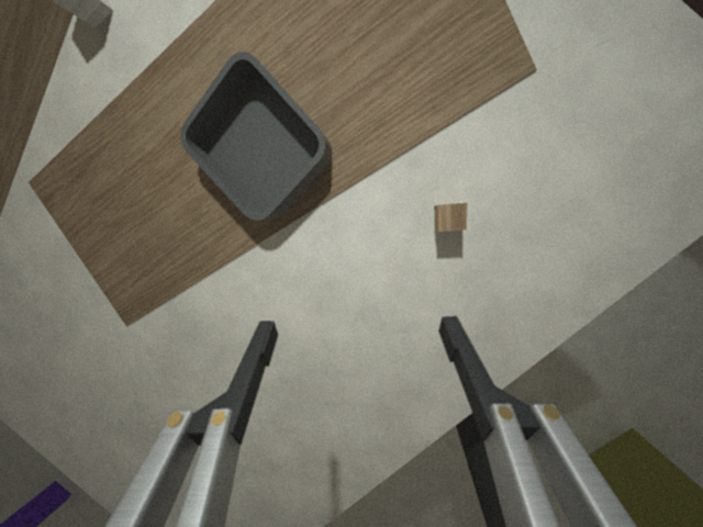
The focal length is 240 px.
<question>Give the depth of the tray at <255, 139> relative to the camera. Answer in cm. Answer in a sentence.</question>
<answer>It's roughly 24.5 cm from the lens.</answer>
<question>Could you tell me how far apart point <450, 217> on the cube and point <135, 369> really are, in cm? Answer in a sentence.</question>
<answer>It's about 44.2 cm.</answer>
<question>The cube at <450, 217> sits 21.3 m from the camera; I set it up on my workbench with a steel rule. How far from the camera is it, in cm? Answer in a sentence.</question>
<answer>It looks closer to 21.3 cm, so I'd double-check that 21.3 m.</answer>
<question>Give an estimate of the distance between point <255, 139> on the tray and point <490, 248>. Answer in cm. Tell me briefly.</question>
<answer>25.5 cm or so.</answer>
